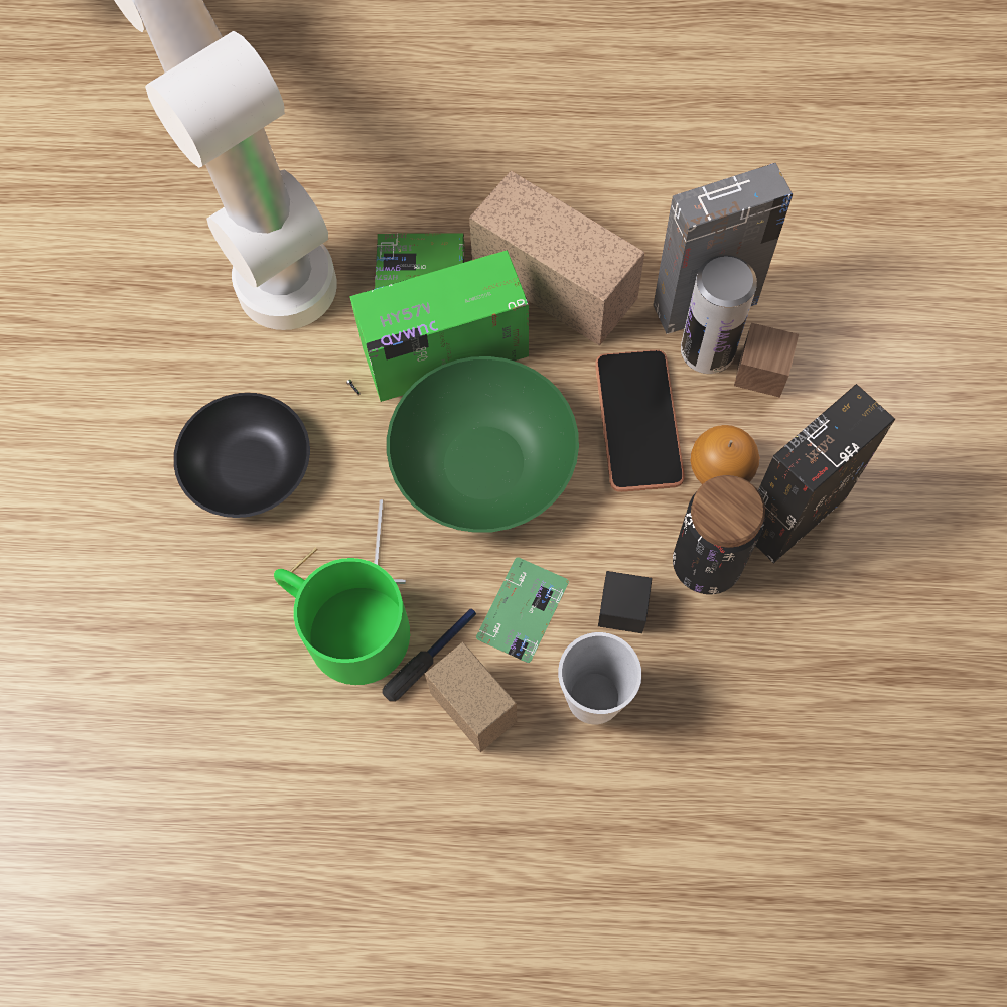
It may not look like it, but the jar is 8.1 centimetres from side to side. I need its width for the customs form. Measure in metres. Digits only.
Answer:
0.081
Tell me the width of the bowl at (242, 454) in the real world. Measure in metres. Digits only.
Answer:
0.171
